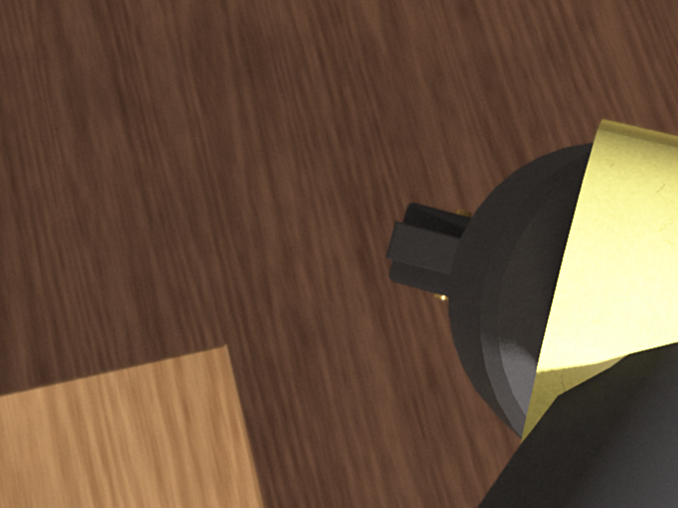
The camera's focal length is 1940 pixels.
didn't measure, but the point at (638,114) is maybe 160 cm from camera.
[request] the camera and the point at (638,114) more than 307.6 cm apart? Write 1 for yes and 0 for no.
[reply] 0
